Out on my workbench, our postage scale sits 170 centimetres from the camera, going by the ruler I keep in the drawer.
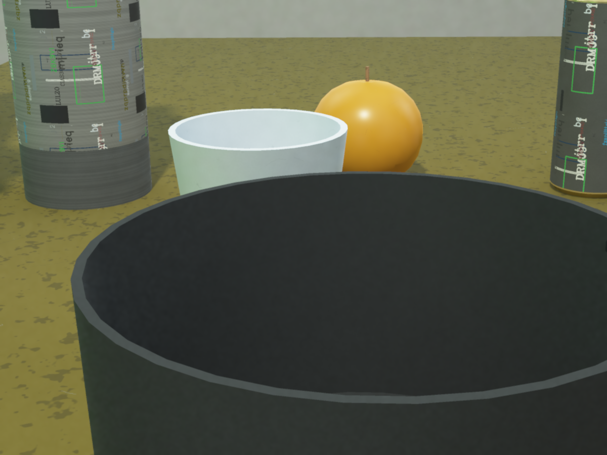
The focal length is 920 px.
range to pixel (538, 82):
101.5 centimetres
